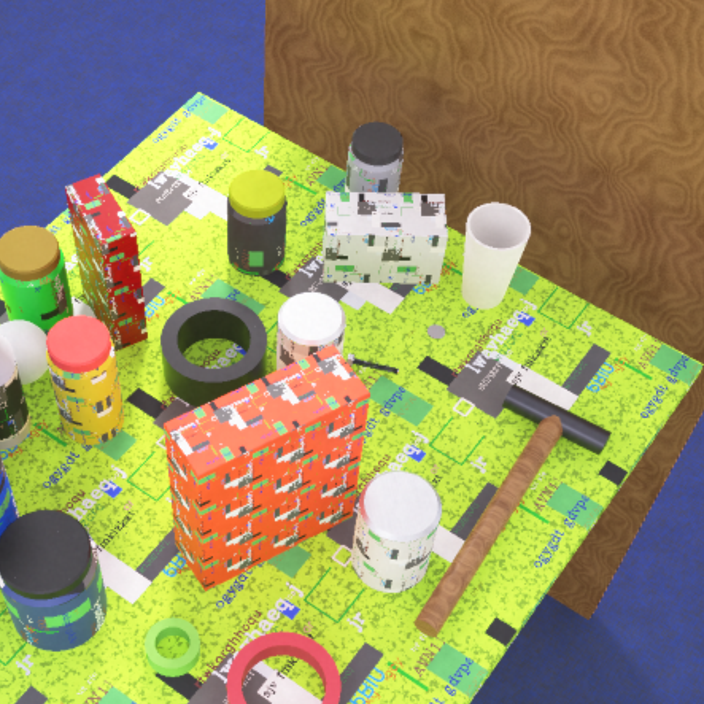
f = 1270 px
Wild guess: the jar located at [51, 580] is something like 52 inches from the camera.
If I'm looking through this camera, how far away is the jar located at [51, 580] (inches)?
~41.2 inches

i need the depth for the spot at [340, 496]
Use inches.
~46.9 inches

